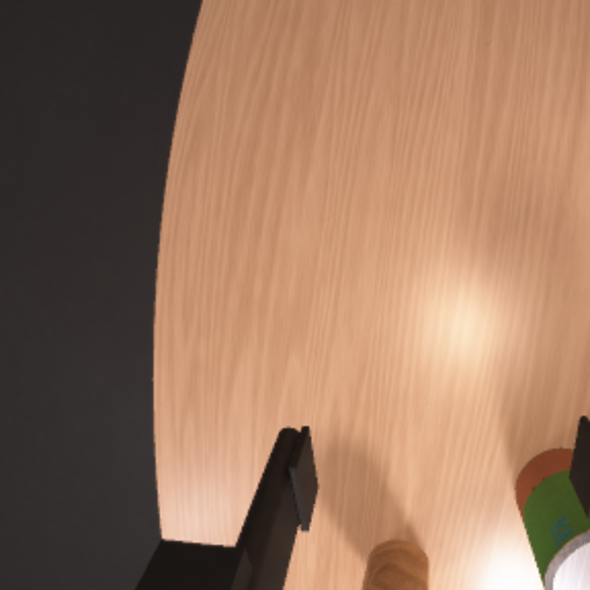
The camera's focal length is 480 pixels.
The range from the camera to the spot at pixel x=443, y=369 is 322 mm.
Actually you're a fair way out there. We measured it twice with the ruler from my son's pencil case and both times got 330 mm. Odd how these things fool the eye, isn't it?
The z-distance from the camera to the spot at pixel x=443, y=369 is 330 mm.
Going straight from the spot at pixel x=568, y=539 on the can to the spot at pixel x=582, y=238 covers 207 mm.
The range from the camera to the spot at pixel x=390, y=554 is 330 mm.
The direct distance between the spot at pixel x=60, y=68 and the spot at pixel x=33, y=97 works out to 125 mm.
